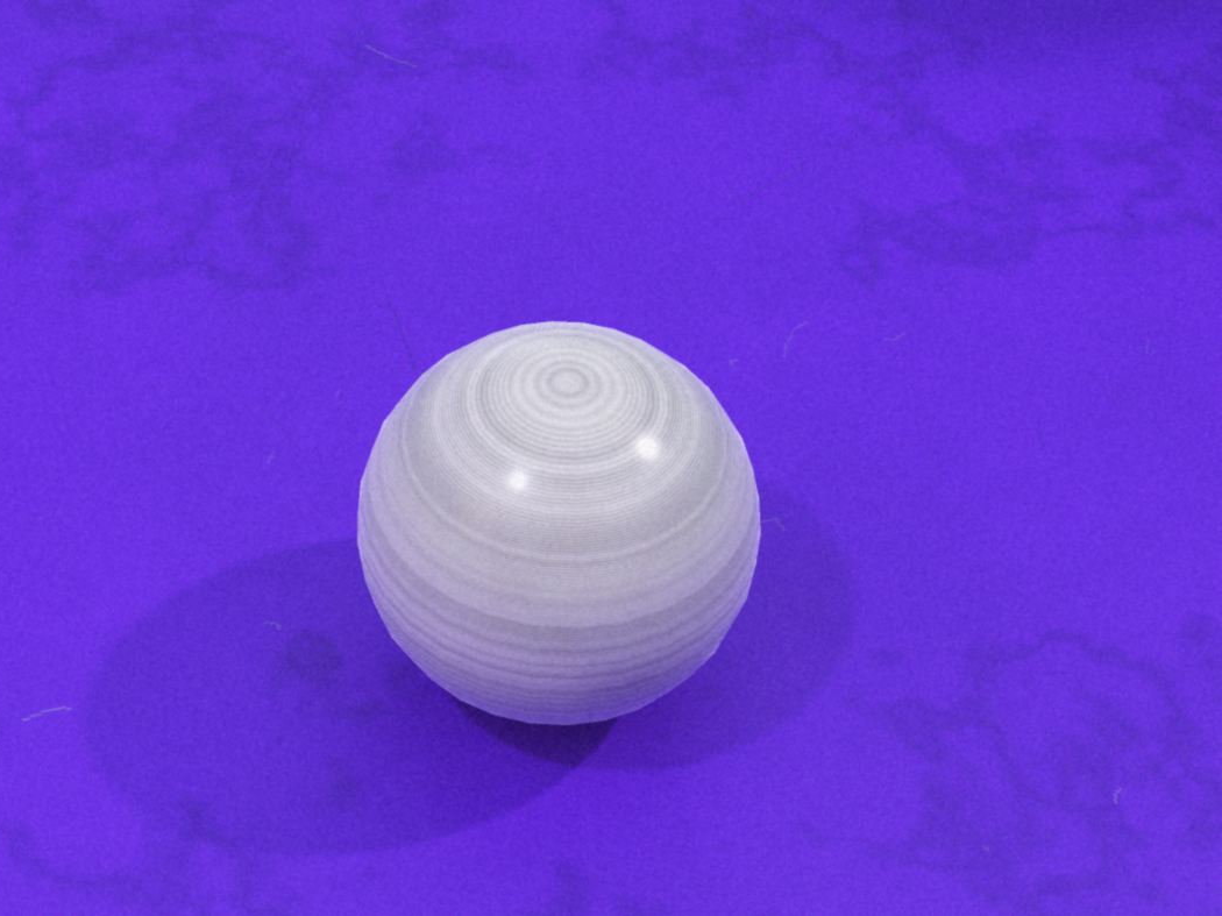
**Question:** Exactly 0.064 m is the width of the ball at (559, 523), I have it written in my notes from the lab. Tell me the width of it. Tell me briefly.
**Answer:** 0.064 m wide.

